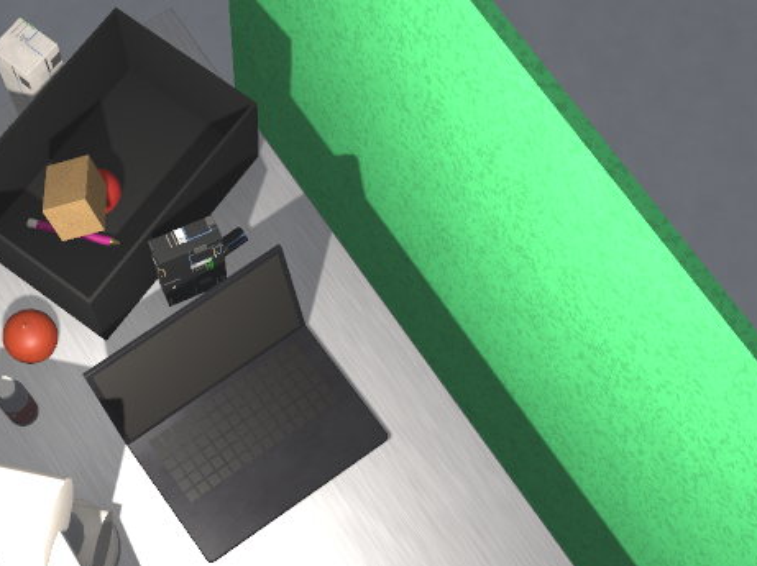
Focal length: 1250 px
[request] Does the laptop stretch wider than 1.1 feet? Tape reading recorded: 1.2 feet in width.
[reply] Yes.
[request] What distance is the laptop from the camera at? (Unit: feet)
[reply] The depth is 6.9 feet.
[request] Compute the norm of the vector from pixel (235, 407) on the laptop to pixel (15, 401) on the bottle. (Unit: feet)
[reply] I get 1.2 feet.
